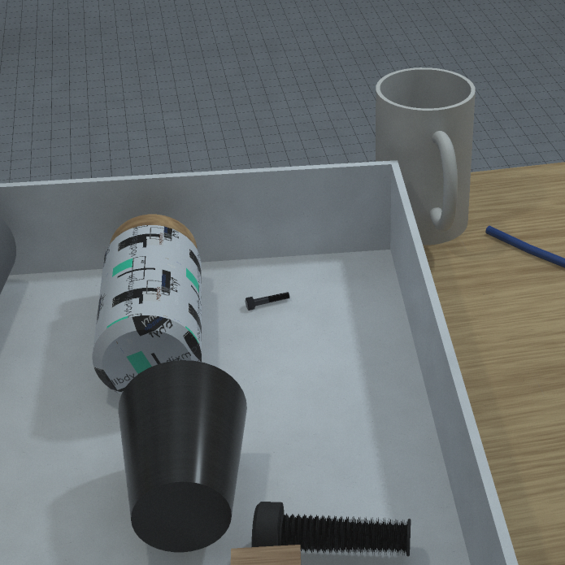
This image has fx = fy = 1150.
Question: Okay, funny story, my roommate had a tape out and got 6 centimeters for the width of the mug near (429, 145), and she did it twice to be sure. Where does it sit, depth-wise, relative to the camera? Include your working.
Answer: Physical size ≈ 6.0 cm (given)
Edge pixels: (375, 156), (471, 156)
Size in the image = 471 − 375 = 96 px
Distance = focal length × physical size ÷ size in the image = 1150 × 6.0 ÷ 96 = 71.9 cm
